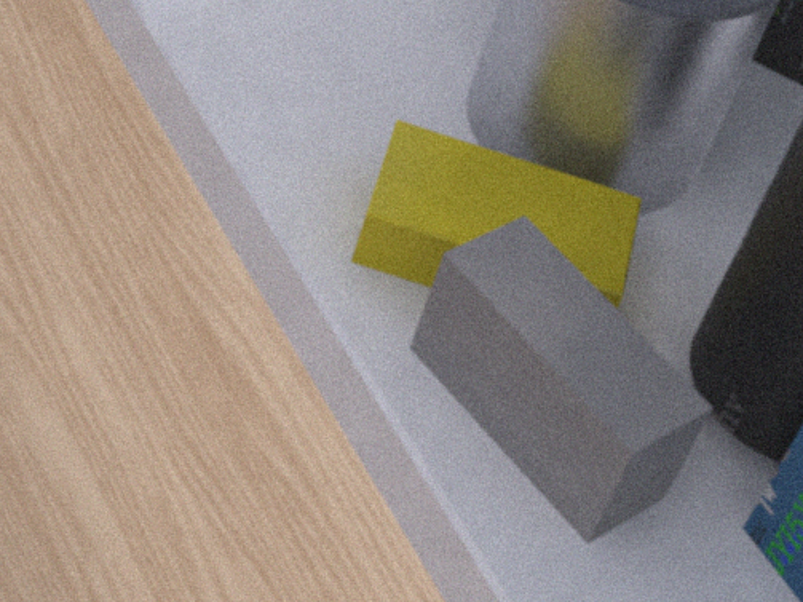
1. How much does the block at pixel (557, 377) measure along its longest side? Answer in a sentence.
That's around 93 millimeters.
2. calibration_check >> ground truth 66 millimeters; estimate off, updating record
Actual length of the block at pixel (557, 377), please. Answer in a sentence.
The answer is 66 millimeters.
